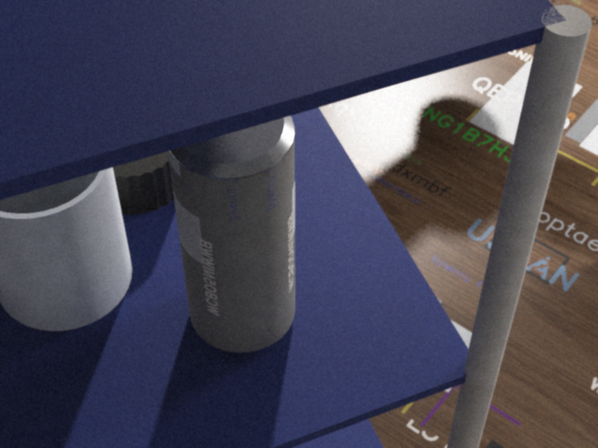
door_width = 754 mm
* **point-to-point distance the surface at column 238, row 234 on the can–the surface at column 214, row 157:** 41 mm.
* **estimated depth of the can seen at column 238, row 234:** 448 mm.
